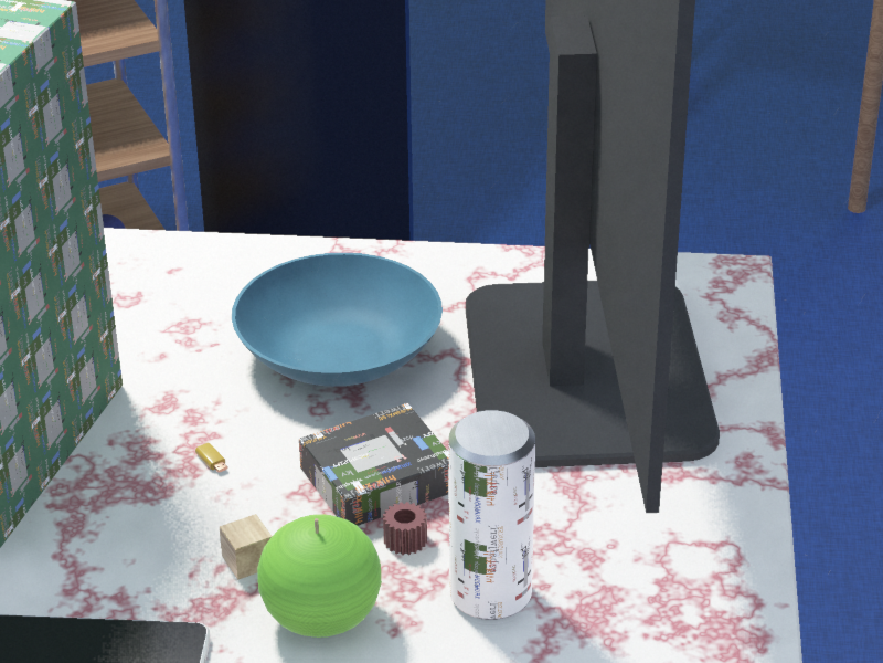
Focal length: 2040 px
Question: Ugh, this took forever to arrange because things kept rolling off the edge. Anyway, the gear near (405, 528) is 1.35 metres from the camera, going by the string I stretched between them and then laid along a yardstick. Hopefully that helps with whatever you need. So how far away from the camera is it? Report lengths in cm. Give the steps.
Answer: Depth = 135.0 cm (as stated)
So the depth is 135.0 cm.
